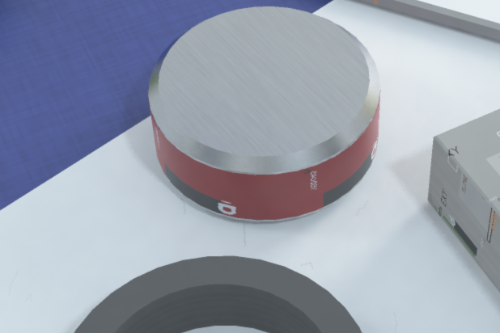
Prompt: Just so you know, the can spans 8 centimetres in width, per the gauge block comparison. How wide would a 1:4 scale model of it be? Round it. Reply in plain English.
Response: That would be 2 centimetres.

